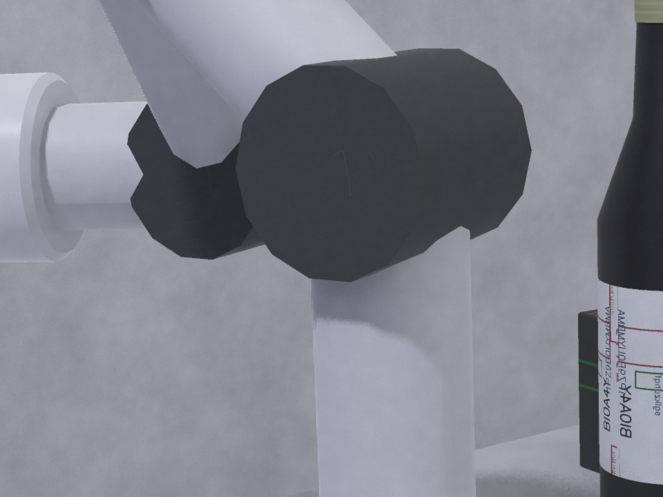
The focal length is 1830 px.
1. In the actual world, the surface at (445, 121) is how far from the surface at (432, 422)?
about 86 mm
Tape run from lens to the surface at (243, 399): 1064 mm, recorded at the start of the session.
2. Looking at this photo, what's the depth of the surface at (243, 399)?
1064 mm
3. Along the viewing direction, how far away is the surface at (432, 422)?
about 472 mm
